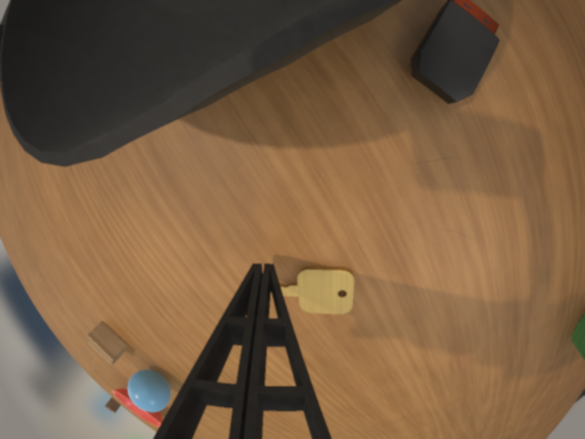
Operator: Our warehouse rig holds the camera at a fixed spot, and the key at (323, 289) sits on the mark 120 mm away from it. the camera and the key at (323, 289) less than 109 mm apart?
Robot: nope
